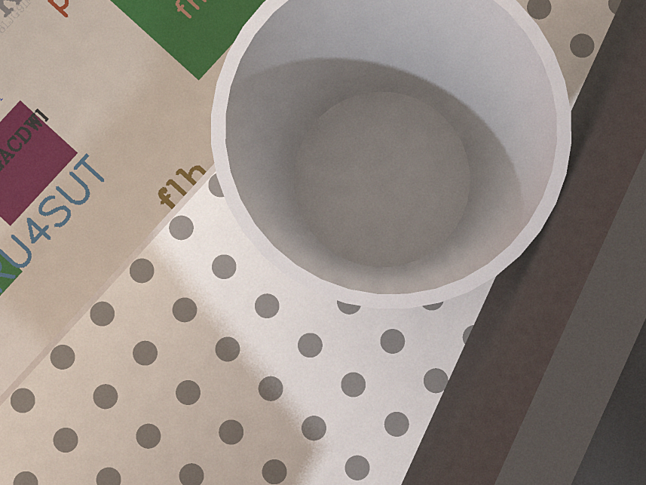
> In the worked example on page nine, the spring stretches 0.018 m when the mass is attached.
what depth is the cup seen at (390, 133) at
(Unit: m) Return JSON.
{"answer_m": 0.472}
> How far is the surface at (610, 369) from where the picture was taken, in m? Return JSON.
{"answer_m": 0.252}
